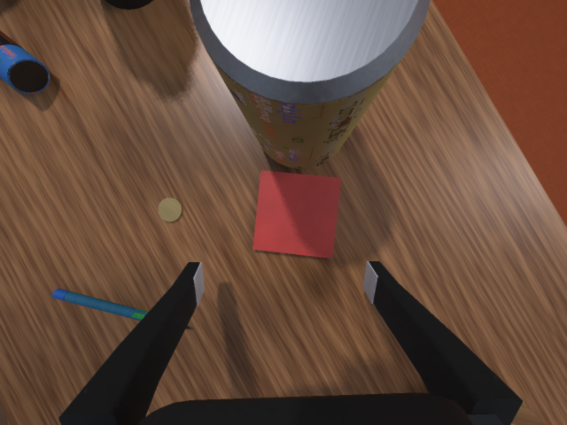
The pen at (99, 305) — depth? Approximately 0.191 m
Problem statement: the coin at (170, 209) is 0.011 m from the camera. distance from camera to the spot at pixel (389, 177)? Approximately 0.186 m
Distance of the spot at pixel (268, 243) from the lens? Approximately 0.186 m
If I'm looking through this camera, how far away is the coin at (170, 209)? 0.011 m can't be right. It looks like about 0.193 m.
